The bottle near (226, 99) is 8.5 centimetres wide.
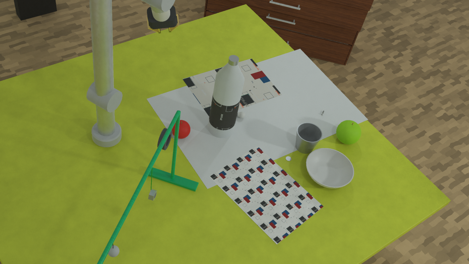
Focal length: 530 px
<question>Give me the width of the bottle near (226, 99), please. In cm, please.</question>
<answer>8.5</answer>
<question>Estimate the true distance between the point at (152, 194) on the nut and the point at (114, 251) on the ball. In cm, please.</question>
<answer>22.6</answer>
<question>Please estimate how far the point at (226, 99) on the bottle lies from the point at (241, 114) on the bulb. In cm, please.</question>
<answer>20.2</answer>
